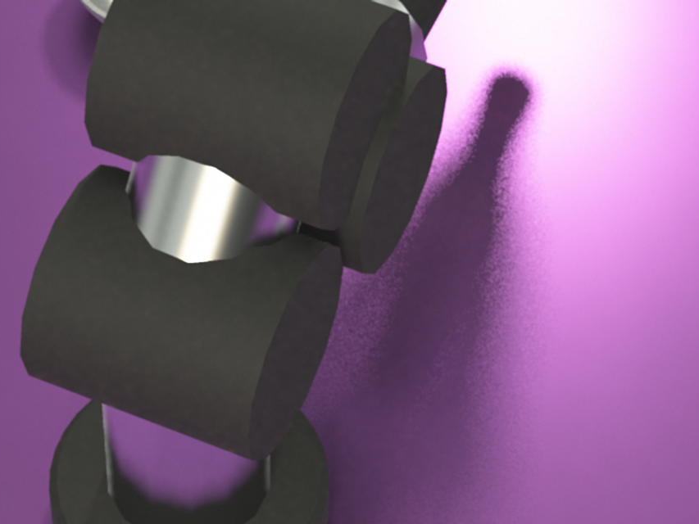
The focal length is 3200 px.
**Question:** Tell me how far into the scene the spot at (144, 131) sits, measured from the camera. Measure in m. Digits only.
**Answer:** 1.41

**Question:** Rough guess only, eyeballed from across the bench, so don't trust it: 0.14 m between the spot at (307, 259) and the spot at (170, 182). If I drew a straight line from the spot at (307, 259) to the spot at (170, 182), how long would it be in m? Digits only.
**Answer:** 0.07

